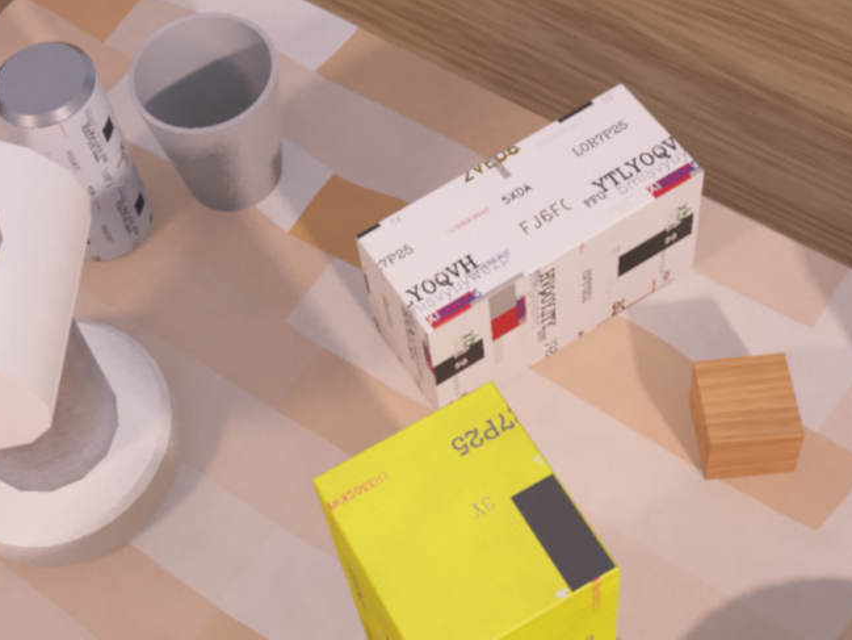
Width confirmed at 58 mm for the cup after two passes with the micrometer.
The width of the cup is 58 mm.
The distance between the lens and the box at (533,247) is 554 mm.
